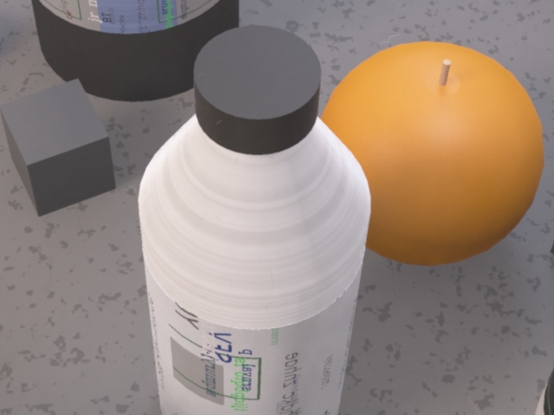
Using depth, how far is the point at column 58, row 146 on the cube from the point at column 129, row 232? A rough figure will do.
4cm
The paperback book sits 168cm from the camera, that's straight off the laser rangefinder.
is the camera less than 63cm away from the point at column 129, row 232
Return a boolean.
true
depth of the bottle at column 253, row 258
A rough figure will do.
29cm
